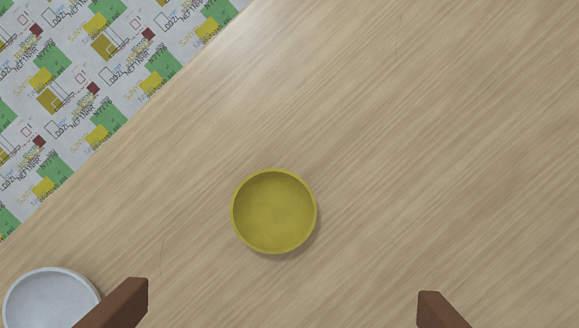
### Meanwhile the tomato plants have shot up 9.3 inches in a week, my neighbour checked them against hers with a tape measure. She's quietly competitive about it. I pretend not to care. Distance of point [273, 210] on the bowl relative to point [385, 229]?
4.4 inches or so.

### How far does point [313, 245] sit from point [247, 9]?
They're about 9.2 inches apart.

